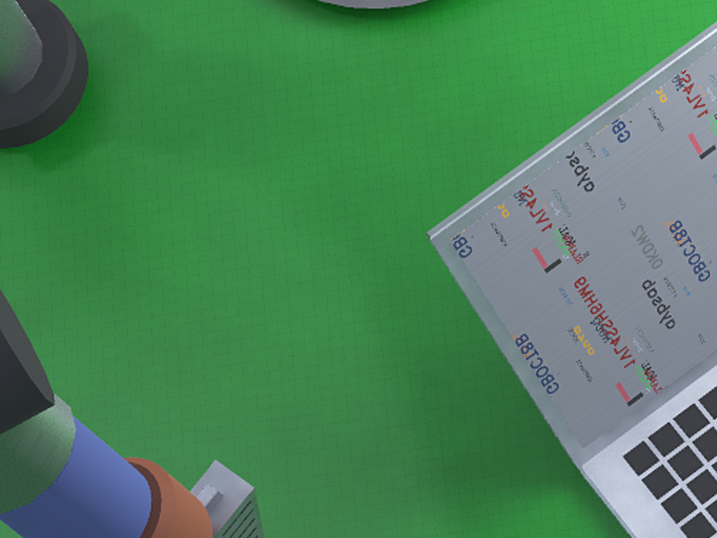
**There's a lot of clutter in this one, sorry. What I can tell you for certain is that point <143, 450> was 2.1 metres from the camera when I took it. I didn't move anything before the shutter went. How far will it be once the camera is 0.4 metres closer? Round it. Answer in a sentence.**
That would be 1.7 metres.

